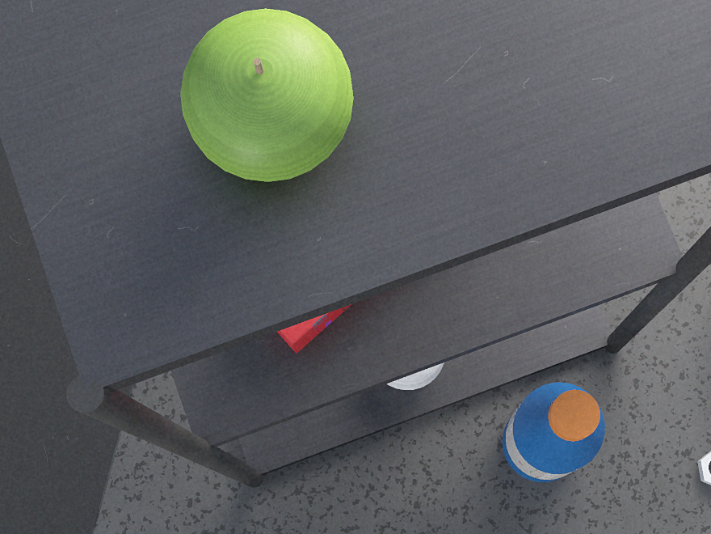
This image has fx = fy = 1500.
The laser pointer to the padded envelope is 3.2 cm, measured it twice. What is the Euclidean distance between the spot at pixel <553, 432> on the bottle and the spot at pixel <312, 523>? about 26.9 cm
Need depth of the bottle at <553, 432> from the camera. about 93 cm
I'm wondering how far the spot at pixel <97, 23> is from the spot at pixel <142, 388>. about 61.9 cm
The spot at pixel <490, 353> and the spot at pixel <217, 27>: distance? about 65 cm
